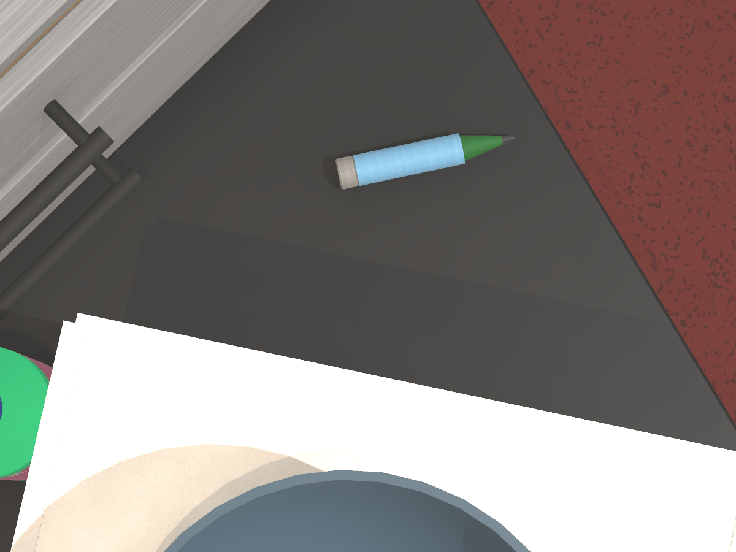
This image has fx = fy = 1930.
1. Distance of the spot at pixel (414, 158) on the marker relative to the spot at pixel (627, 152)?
71.9 cm
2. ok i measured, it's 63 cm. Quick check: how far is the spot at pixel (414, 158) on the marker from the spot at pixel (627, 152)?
63 cm
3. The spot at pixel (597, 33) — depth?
158 cm
